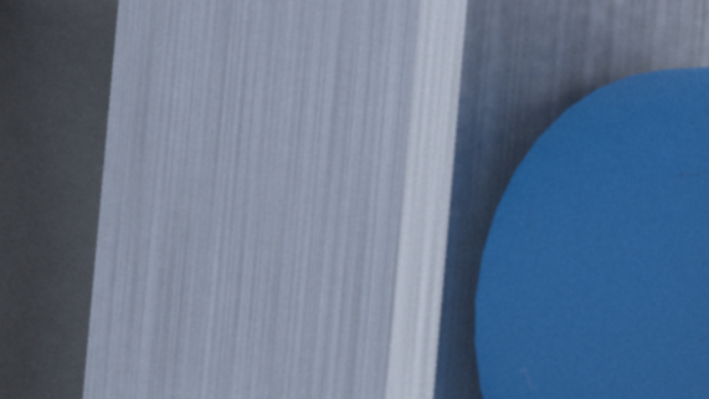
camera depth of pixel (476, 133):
0.285 meters
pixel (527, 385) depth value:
0.275 meters
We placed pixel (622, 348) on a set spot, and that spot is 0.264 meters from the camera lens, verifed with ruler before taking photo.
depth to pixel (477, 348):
0.281 meters
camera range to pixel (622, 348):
0.264 meters
